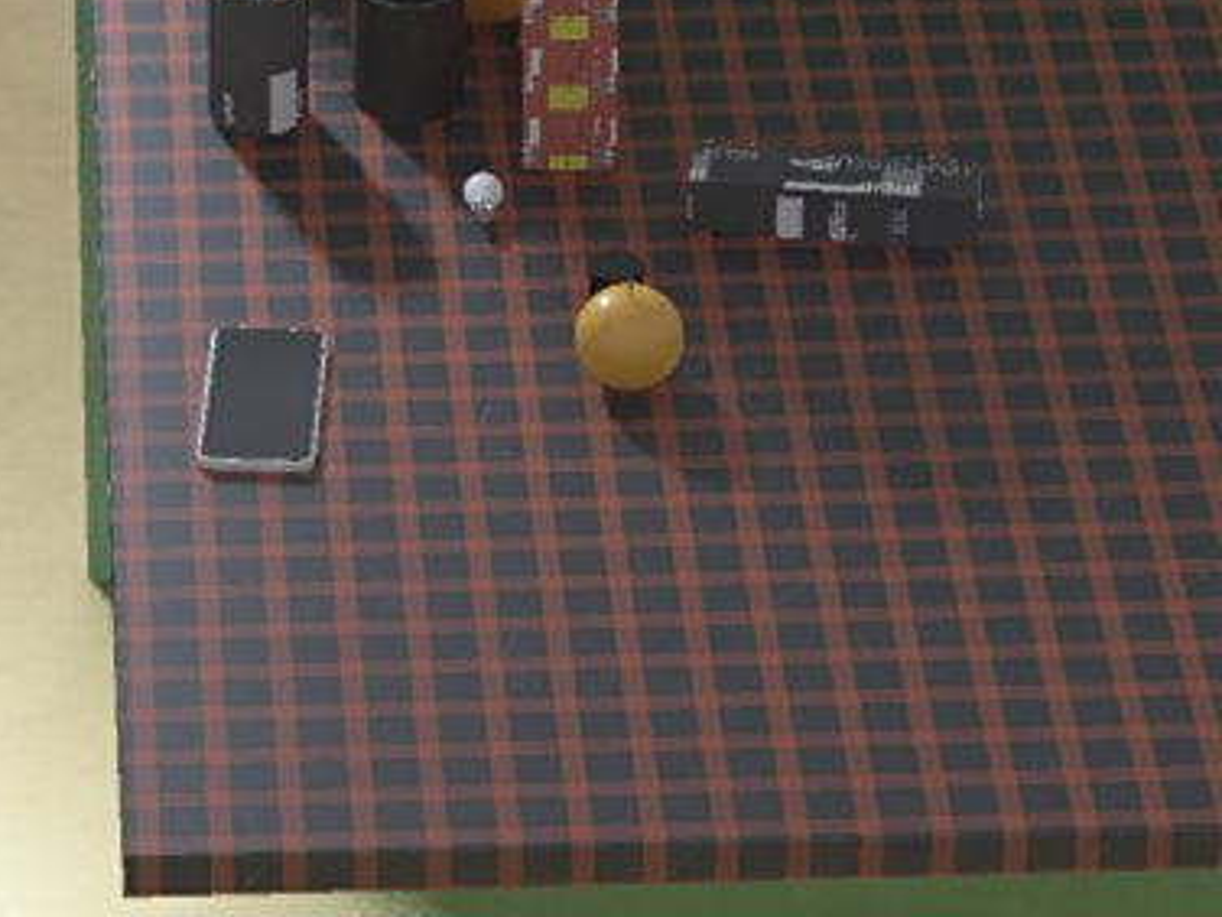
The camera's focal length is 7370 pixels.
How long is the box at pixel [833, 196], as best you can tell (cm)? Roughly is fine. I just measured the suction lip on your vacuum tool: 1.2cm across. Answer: 18
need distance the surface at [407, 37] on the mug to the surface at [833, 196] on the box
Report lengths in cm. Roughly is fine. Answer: 30
